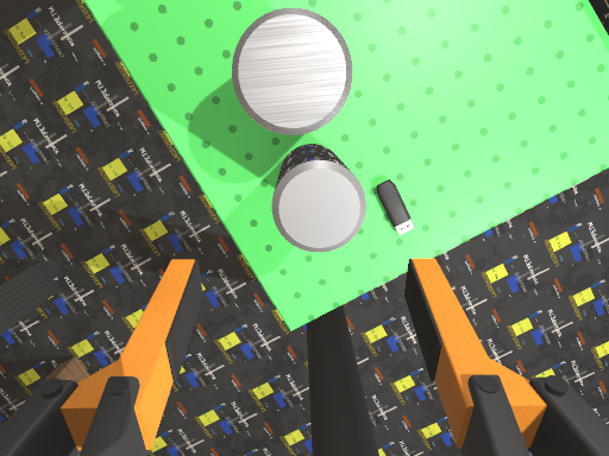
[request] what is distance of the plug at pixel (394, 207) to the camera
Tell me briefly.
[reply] Roughly 14.7 inches.
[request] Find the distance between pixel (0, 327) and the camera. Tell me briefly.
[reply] Estimated at 40.9 inches.
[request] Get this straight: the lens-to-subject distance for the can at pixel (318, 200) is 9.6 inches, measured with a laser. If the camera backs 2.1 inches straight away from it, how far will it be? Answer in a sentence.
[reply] Going by the figure you gave, it's 11.7 inches.
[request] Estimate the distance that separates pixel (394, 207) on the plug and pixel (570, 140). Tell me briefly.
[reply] 6.1 inches
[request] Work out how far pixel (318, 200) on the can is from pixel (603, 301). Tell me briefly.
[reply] 56.2 inches
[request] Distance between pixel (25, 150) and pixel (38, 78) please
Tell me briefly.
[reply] Straight line: 7.6 inches.
